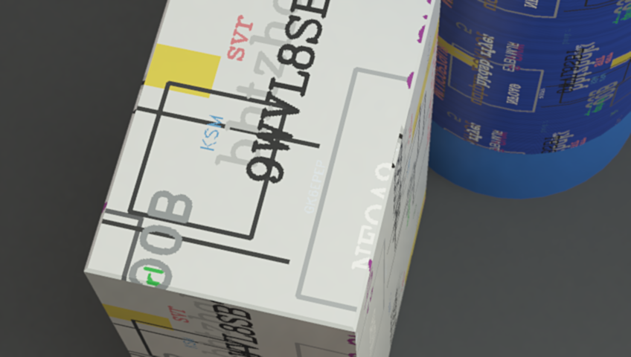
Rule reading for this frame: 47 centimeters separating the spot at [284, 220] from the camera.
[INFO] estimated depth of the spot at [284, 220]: 47 centimeters
